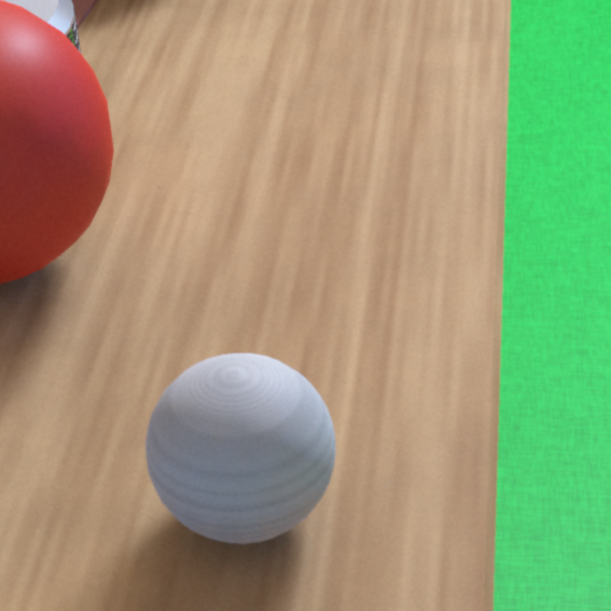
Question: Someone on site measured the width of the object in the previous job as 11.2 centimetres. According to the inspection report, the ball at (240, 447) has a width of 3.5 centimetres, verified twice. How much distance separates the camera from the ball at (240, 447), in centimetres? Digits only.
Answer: 27.1

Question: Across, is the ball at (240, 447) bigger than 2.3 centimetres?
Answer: yes

